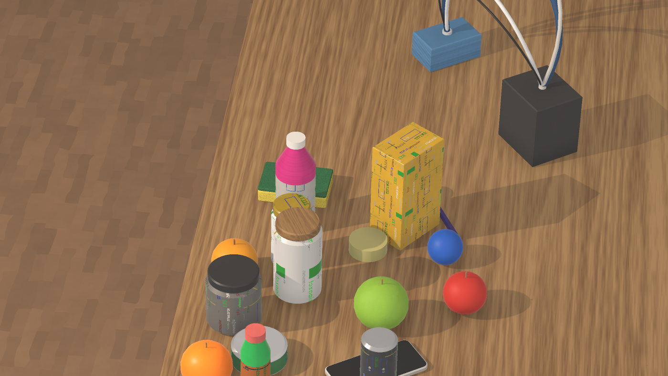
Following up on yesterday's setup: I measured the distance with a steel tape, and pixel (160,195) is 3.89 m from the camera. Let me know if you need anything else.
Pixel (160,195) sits 3.89 m from the camera.
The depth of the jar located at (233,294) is 2.69 m.
